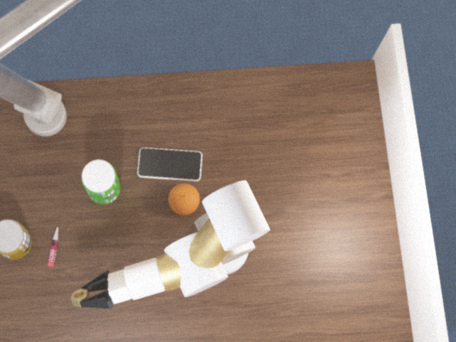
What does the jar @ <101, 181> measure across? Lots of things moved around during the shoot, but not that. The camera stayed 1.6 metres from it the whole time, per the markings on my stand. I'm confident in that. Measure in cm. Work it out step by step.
Distance from the camera = 160.0 cm (as stated)
Edges: (85, 189), (116, 174)
Span in pixels = sqrt((116 - 85)**2 + (189 - 174)**2) = 34 px
Focal length ~ 870 px
True span = distance from the camera * span in pixels / focal length = 160.0 * 34 / 870 = 6.3 cm
